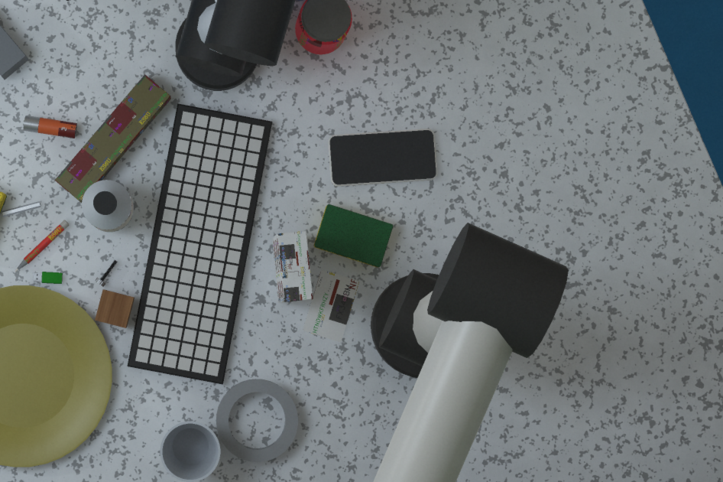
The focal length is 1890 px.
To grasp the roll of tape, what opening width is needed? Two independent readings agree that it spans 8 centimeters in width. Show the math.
Actual size ≈ 8.0 cm (given)
There's nothing to calculate: the width is 8.0 cm.
